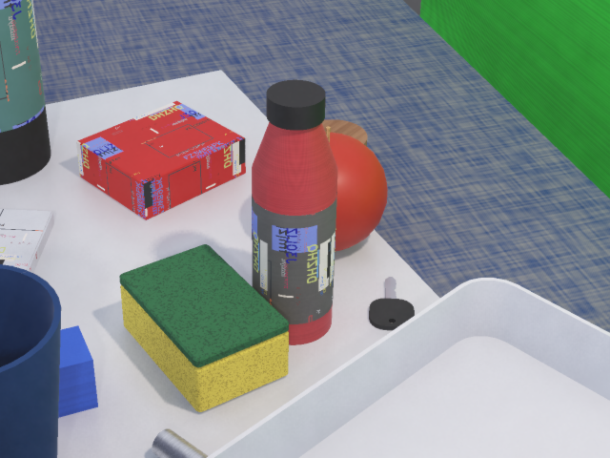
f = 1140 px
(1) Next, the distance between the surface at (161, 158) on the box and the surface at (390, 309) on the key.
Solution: 19.1 cm
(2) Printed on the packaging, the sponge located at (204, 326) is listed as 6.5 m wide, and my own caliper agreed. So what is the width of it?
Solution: Roughly 6.5 cm. The 6.5 m figure must have the wrong number or unit.
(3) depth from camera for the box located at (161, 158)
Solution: 74.7 cm
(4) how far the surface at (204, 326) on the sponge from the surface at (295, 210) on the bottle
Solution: 7.7 cm
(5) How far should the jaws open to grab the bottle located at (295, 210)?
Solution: 4.4 cm
